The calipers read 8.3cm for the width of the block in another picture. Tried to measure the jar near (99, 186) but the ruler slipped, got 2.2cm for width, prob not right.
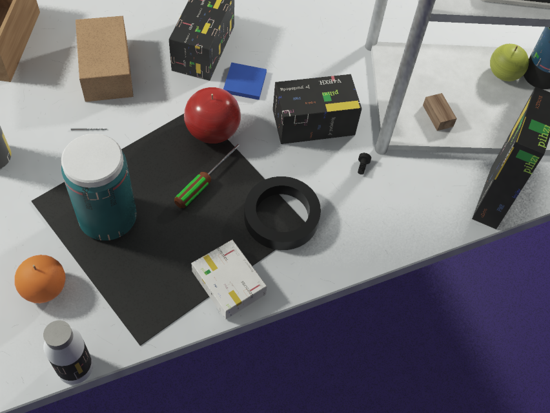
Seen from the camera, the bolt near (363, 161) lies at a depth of 110.7cm.
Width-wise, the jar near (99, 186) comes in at 7.6cm.
